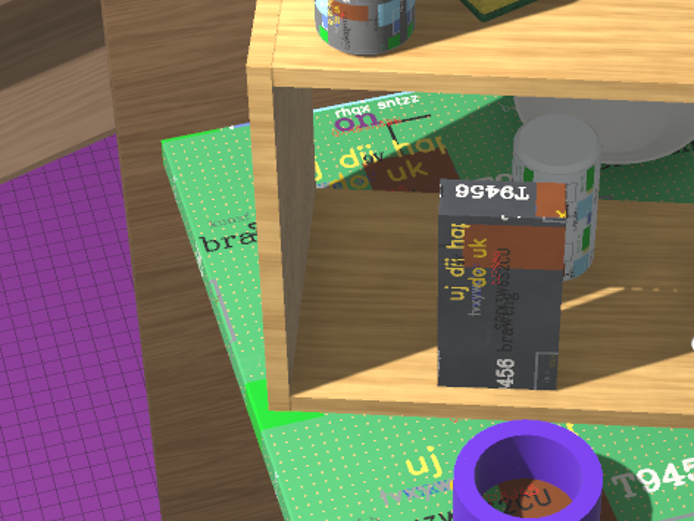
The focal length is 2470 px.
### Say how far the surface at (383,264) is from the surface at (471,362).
Roughly 0.15 meters

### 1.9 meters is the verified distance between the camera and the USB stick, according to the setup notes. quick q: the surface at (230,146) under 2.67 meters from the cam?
Yep

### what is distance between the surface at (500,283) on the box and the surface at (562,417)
Roughly 0.13 meters

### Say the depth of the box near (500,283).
Roughly 1.75 meters

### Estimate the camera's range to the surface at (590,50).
Roughly 1.61 meters

